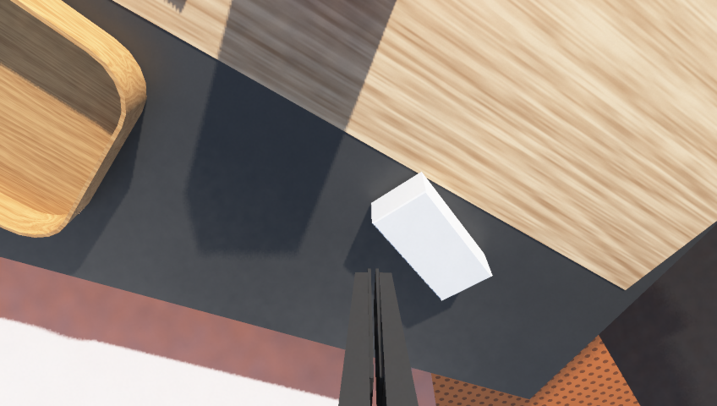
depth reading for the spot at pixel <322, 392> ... 56.8 cm.
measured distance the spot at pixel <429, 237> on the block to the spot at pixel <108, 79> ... 22.5 cm.
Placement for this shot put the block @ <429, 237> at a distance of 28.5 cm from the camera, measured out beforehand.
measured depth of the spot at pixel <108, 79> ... 25.3 cm.
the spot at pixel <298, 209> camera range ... 30.6 cm.
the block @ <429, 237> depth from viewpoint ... 28.5 cm.
